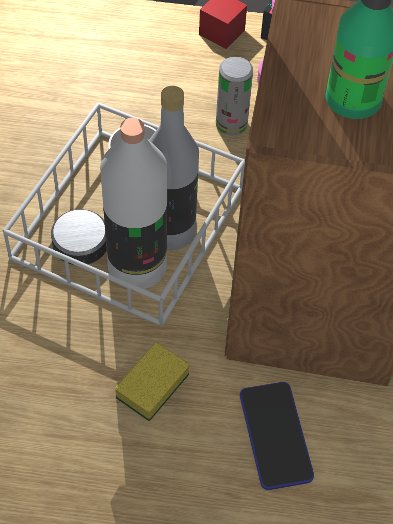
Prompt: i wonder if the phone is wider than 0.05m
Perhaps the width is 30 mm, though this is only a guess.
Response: yes

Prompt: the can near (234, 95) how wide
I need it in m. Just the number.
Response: 0.05

